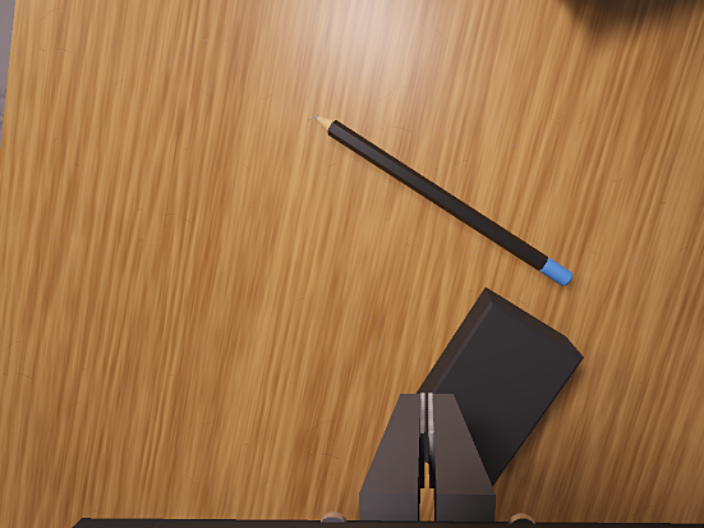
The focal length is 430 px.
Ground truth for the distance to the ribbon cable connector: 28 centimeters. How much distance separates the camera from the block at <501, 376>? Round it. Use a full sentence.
The depth at the block at <501, 376> is 18 centimeters.

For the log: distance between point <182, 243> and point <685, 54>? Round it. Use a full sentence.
Measured in 3D, the distance from point <182, 243> to point <685, 54> is 25 centimeters.

